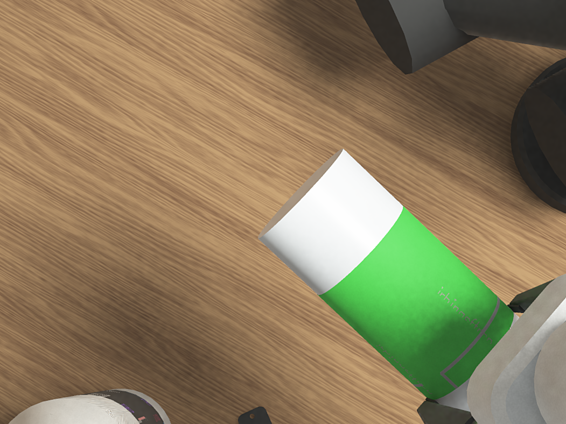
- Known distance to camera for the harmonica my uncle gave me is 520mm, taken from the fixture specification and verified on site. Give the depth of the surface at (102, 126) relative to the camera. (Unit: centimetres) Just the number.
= 95.7
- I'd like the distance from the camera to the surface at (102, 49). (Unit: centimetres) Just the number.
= 96.5
